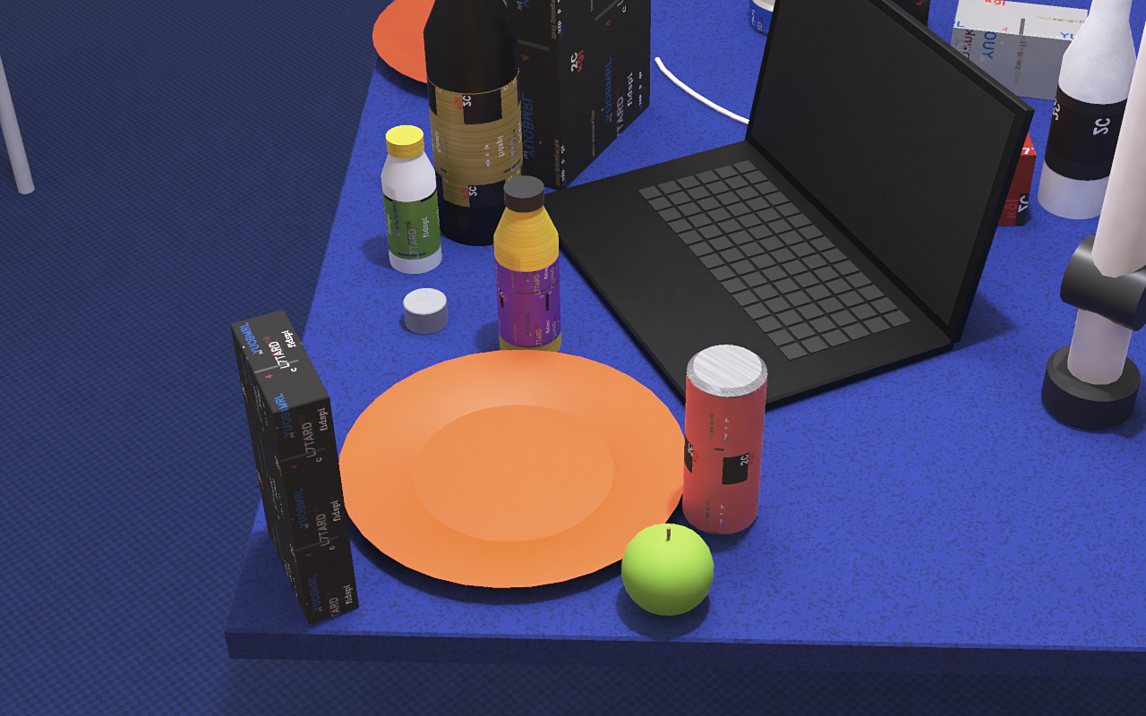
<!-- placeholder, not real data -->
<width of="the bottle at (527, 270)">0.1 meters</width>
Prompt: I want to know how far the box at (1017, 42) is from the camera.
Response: 1.61 meters

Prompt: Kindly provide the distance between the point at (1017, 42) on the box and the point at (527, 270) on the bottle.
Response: 0.6 meters

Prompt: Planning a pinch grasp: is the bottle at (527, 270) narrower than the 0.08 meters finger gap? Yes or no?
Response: yes

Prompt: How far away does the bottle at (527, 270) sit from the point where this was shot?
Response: 1.29 meters

